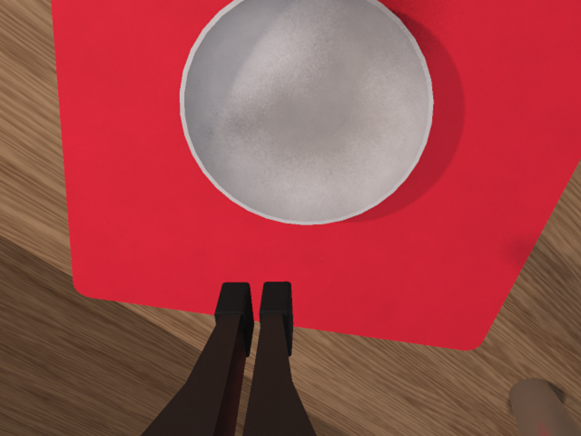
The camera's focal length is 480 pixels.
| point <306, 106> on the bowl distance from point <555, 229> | 25.8cm |
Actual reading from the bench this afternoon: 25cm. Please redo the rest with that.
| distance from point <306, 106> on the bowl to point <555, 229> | 25cm |
